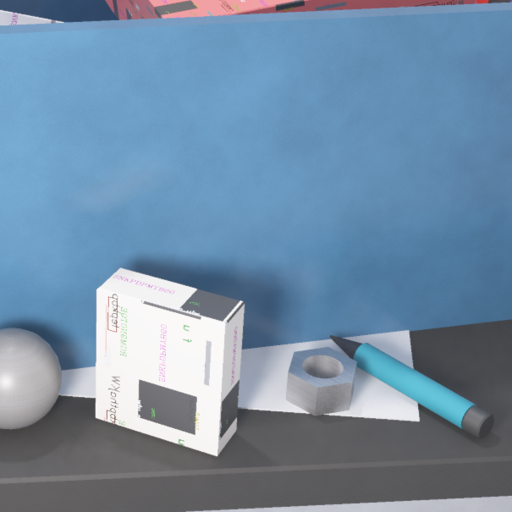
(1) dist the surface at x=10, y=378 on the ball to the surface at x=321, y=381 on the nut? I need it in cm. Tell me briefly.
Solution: Straight line: 18.2 cm.
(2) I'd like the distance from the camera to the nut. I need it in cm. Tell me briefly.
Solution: Approximately 80.4 cm.
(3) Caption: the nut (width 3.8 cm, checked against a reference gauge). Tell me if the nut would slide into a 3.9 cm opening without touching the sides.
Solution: Yes
